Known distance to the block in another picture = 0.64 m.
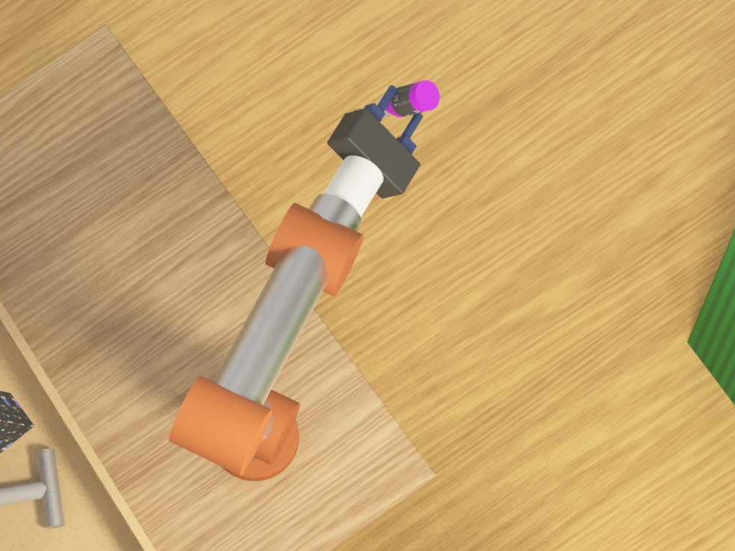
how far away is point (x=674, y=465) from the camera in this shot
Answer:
5.7 m
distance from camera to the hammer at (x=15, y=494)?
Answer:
5.04 m
